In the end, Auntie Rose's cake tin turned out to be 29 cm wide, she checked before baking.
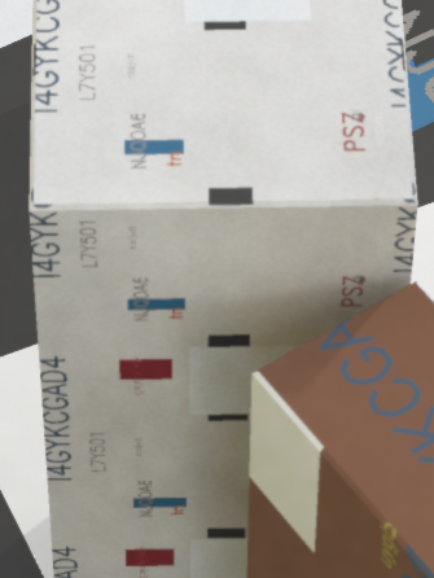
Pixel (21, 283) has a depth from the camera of 78.1 cm.
